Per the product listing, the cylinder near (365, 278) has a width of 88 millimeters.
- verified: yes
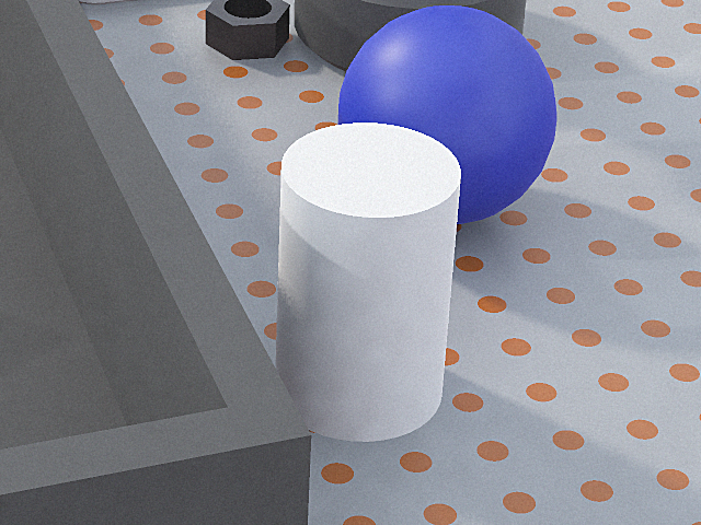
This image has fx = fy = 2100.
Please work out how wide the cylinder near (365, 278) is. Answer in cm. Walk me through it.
Real size ≈ 8.8 cm (as stated)
There's nothing to calculate: the width is 8.8 cm.
